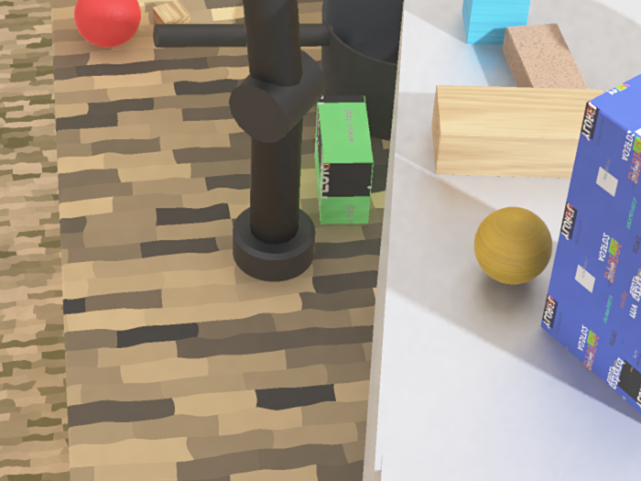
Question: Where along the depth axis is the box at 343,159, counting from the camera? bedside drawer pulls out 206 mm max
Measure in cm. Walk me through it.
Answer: Actual size ≈ 11.7 cm
Endpoints: (344, 95), (344, 223)
Size in the image = 223 - 95 = 128 px
Focal length ≈ 1520 px
Distance = focal length * actual size / size in the image = 1520 * 11.7 / 128 = 138.9 cm
